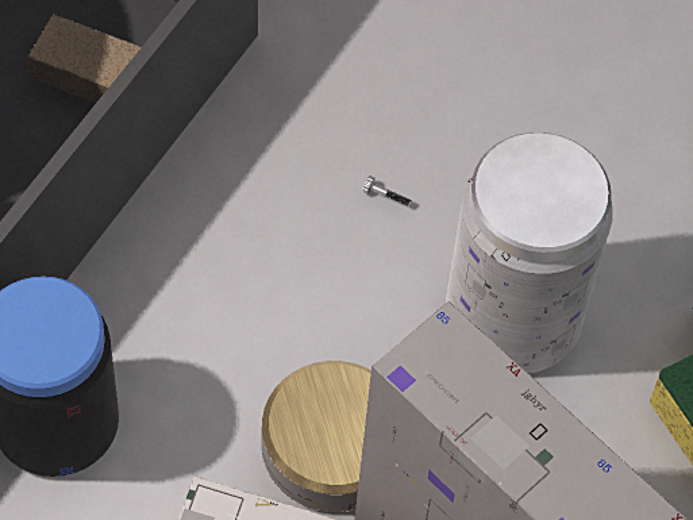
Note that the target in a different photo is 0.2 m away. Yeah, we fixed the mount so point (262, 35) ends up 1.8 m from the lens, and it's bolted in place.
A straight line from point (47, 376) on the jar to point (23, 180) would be 0.3 m long.
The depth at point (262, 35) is 1.8 m.
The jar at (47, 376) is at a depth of 1.5 m.
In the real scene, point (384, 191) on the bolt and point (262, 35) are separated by 0.2 m, point to point.
